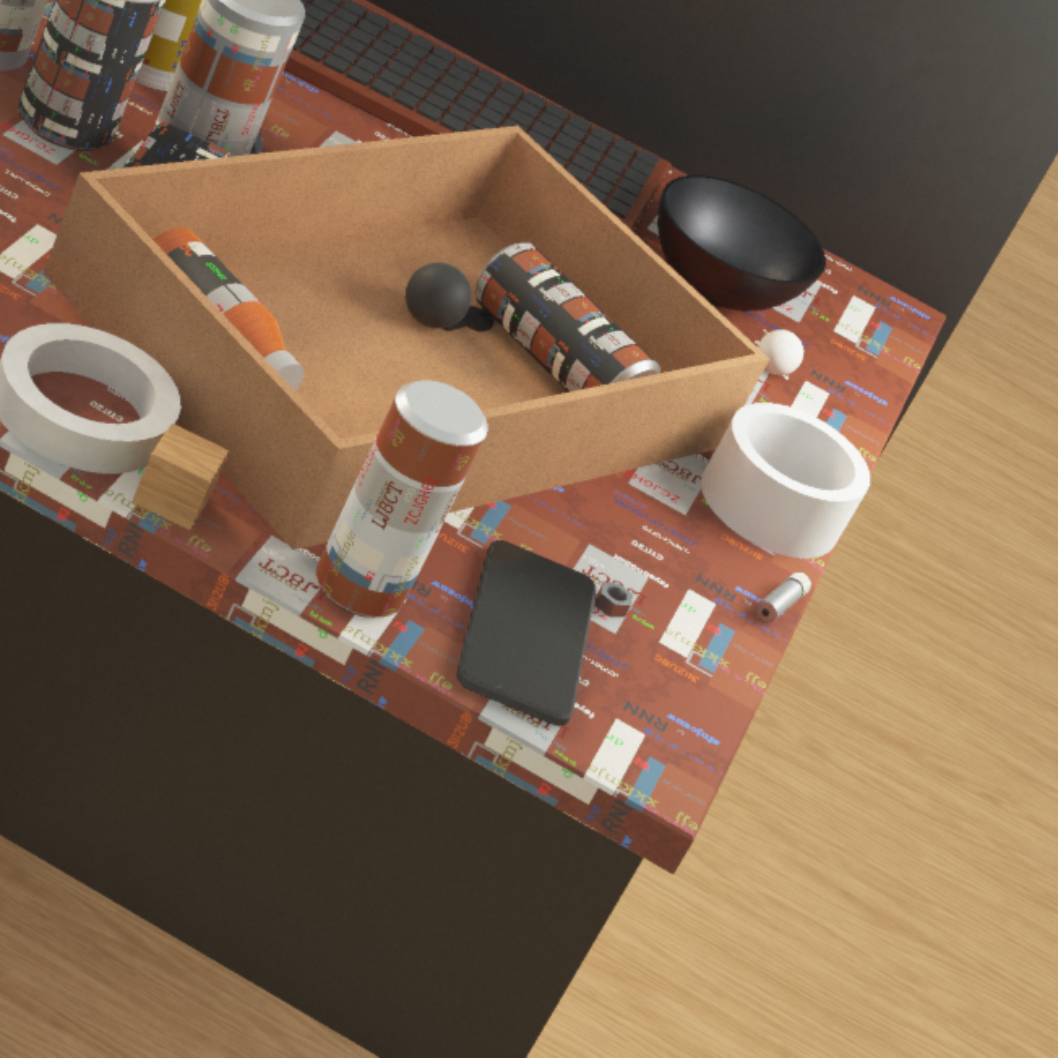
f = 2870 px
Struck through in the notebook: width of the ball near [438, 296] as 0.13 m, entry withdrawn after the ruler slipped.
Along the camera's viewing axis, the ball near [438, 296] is 1.83 m out.
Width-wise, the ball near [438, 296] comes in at 0.04 m.
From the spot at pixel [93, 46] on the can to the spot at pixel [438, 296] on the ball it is 0.27 m.
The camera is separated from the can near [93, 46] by 1.82 m.
